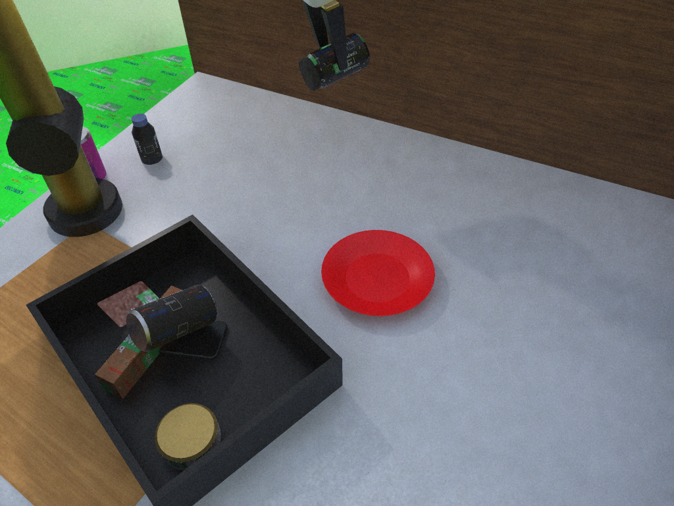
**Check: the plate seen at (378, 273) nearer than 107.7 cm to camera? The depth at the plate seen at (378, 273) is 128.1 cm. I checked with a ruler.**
no

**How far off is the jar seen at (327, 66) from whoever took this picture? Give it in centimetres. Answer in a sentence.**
The camera is 124.7 cm from the jar seen at (327, 66).

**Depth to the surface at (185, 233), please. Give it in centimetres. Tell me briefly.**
128.8 cm from the camera.

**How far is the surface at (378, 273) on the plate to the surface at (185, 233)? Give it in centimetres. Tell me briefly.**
Straight line: 44.8 cm.

